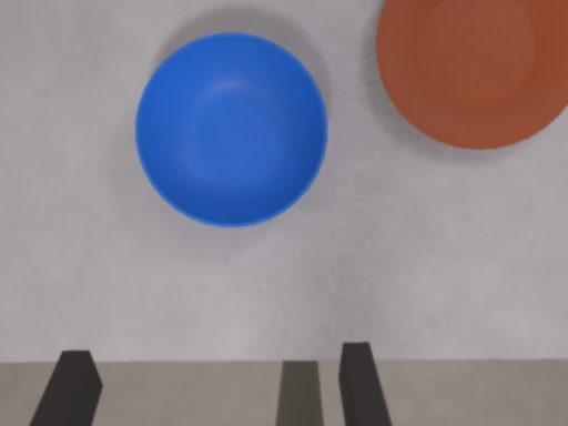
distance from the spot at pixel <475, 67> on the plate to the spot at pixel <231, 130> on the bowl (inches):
9
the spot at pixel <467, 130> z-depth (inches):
16
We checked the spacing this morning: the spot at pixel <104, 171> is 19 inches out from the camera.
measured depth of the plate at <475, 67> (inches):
18
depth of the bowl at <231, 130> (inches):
19
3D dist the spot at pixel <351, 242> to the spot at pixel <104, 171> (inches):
10
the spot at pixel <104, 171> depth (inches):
19
